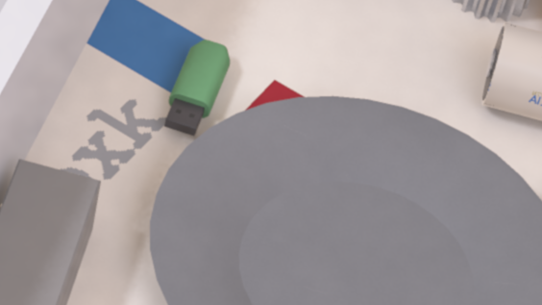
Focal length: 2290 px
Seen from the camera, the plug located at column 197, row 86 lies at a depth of 861 millimeters.
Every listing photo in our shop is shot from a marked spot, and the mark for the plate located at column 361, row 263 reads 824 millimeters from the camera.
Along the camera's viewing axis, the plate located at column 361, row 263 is 824 millimeters out.
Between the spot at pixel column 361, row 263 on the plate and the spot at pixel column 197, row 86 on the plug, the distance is 96 millimeters.
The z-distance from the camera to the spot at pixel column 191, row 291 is 791 millimeters.
